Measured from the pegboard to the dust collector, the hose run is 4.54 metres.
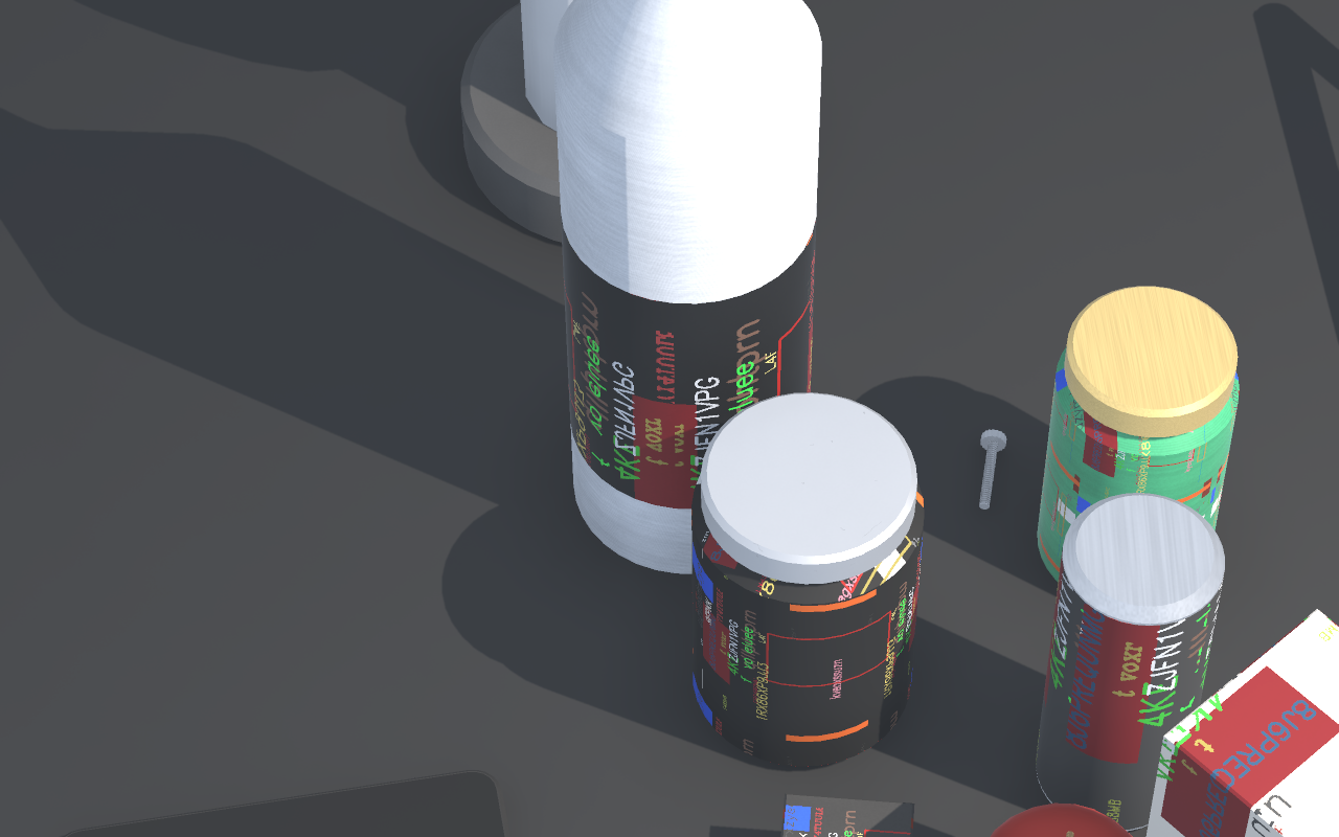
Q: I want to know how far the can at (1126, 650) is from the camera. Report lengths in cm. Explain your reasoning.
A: Physical span ~ 5.2 cm
Endpoints: (1050, 645), (1206, 674)
Span in pixels = sqrt((1206 - 1050)**2 + (674 - 645)**2) = 159 px
Focal length ~ 3730 px
Distance = focal length * physical span / span in pixels = 3730 * 5.2 / 159 = 122.0 cm
